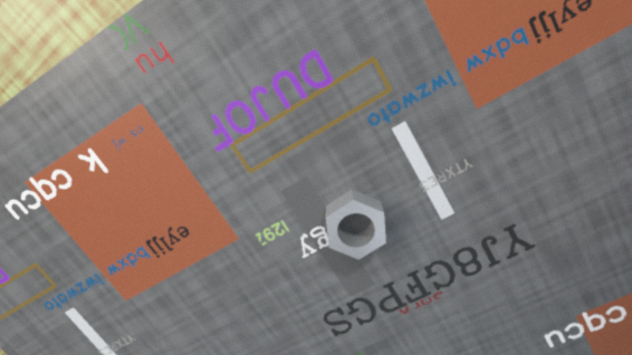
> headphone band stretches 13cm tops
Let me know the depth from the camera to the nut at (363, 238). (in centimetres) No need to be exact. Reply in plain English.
22cm.
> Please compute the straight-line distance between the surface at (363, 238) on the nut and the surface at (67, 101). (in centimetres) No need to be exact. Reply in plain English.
Close to 19cm.
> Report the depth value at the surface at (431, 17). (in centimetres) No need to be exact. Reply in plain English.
That's 19cm.
